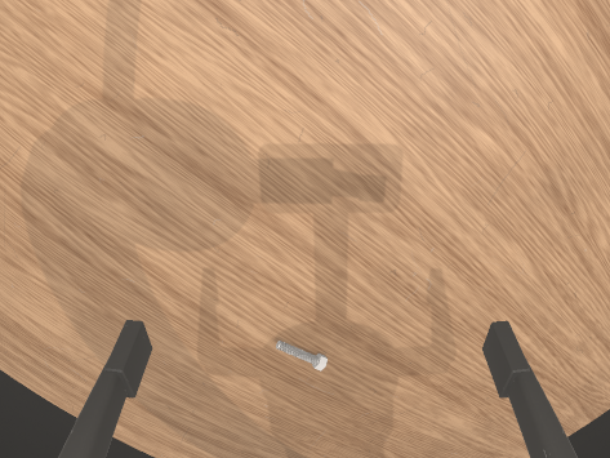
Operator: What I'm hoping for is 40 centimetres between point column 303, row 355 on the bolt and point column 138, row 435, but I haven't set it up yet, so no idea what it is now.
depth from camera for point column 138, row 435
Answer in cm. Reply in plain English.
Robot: The distance from the camera to point column 138, row 435 is 34.1 centimeters.
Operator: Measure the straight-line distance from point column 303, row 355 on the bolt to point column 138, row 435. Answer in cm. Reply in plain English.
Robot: The 3D distance between point column 303, row 355 on the bolt and point column 138, row 435 comes to 20.3 centimeters.
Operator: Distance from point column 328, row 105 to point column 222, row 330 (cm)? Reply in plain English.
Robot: Taking depth into account, point column 222, row 330 and point column 328, row 105 are 15.5 centimeters apart.
